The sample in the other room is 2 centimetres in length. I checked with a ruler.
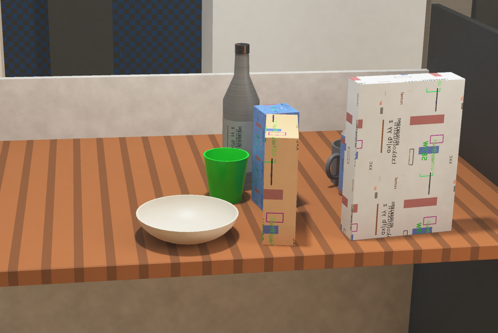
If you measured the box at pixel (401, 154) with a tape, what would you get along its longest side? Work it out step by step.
Depth ≈ 175.6 cm
Endpoints: (398, 235), (407, 74)
Span in pixels = √((407 − 398)² + (235 − 74)²) = 161 px
Focal length ≈ 960 px
Physical span = depth × span in pixels ÷ focal length = 175.6 × 161 ÷ 960 = 29.4 cm
